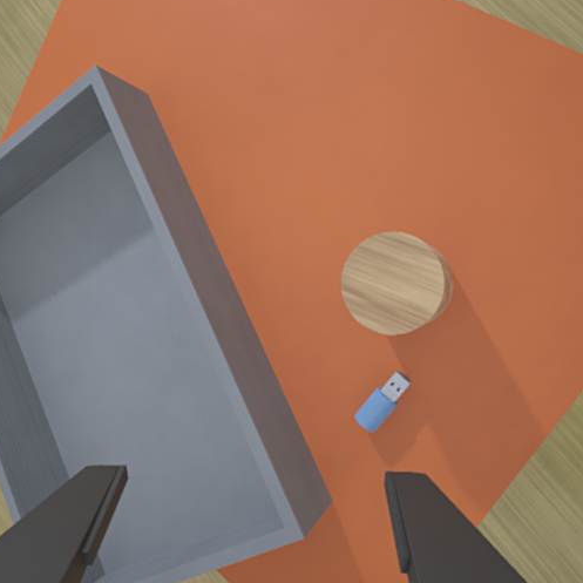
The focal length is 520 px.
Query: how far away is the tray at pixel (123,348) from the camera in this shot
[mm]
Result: Depth: 302 mm.
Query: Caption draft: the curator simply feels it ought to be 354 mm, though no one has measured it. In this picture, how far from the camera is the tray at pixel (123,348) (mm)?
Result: It's 302 mm away.
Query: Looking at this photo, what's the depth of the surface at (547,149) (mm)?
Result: It's roughly 222 mm from the lens.
